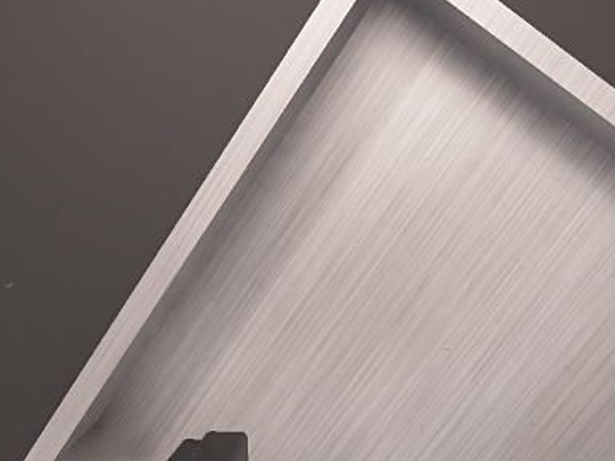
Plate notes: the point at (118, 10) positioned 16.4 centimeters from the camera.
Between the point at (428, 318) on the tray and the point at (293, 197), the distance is 4.4 centimeters.
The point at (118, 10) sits 16.4 centimeters from the camera.
